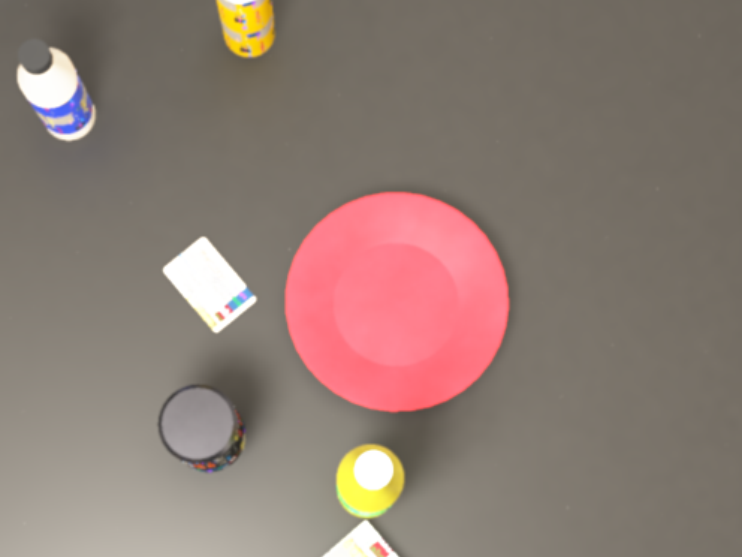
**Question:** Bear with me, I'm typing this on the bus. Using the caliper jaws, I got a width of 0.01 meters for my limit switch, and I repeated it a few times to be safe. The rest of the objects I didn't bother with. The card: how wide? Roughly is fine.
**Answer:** roughly 0.05 meters

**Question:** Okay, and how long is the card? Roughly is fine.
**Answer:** It's 0.09 meters long.

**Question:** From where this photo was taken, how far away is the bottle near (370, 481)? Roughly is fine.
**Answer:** I'd estimate 1.02 meters.

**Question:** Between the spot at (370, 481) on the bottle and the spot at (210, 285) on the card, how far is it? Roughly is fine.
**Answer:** About 0.35 meters.

